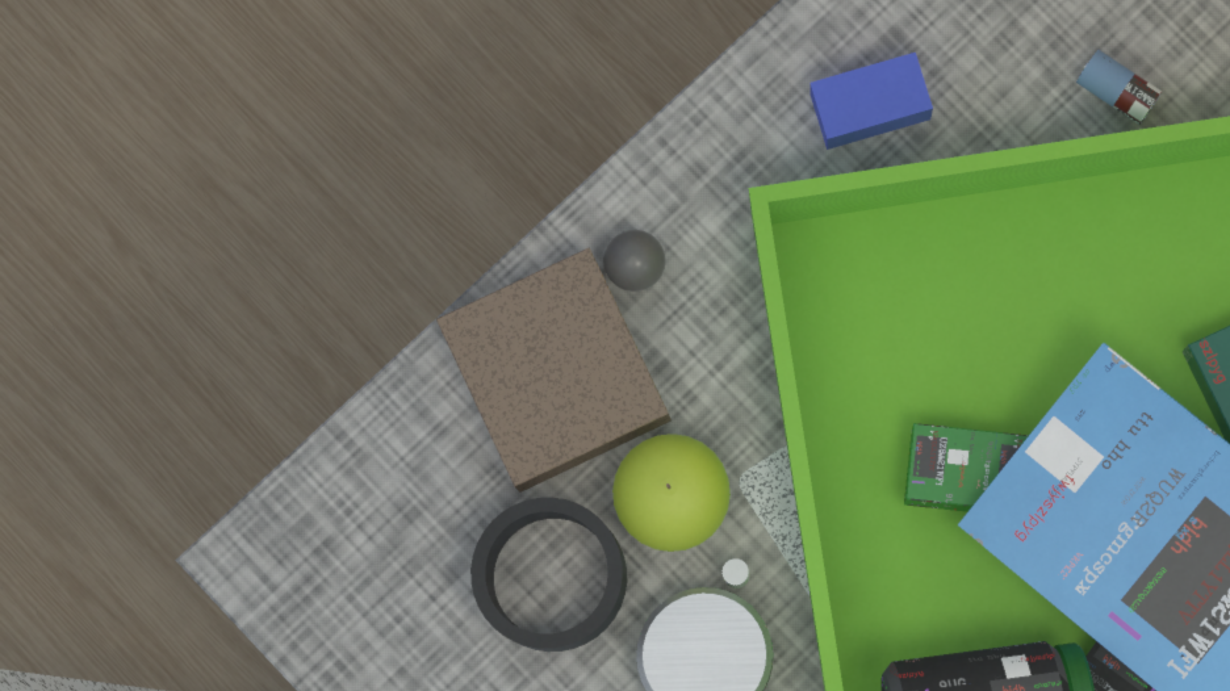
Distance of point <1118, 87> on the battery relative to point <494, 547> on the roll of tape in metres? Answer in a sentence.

The Euclidean distance from point <494, 547> on the roll of tape to point <1118, 87> on the battery measures 0.5 m.

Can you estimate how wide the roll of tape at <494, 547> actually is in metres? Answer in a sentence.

Measured across, the roll of tape at <494, 547> comes to 0.1 m.

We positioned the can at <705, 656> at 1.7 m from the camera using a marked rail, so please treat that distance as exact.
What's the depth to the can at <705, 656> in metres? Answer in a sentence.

The camera sees the can at <705, 656> at a depth of 1.7 m.

